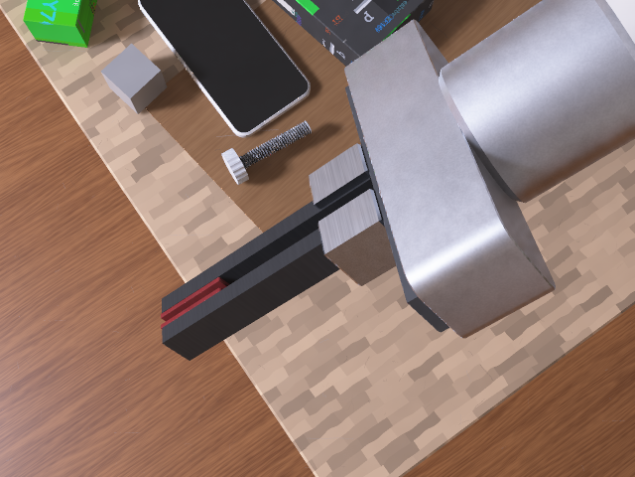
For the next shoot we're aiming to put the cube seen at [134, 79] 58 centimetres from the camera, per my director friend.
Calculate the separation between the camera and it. 68.4 centimetres, roughly.
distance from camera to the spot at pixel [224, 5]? I'd say 72.9 centimetres.
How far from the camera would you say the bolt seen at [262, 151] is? Approximately 68.9 centimetres.
